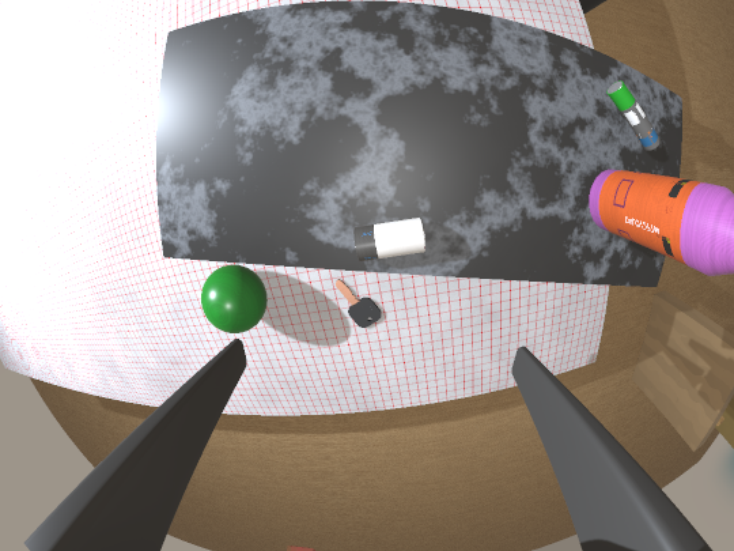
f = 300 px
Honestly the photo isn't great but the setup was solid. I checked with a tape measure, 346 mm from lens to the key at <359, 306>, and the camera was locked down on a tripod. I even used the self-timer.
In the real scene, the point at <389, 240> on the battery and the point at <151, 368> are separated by 477 mm, point to point.
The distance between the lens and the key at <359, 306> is 346 mm.
